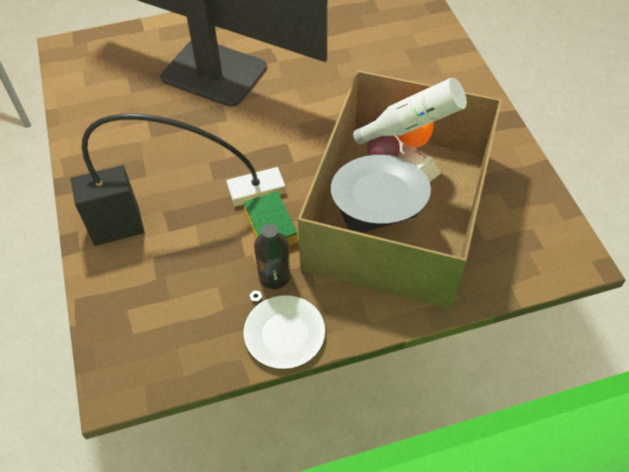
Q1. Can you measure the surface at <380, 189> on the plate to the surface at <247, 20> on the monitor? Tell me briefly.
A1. Close to 0.49 metres.

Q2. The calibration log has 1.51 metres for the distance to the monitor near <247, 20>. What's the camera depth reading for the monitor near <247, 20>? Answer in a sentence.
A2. It's 1.51 metres away.

